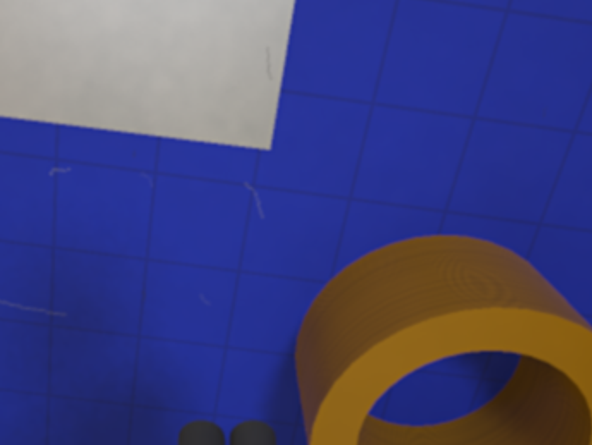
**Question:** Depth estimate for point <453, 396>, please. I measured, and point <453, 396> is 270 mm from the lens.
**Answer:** 270 mm

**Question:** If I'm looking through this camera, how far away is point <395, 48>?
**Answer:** 202 mm

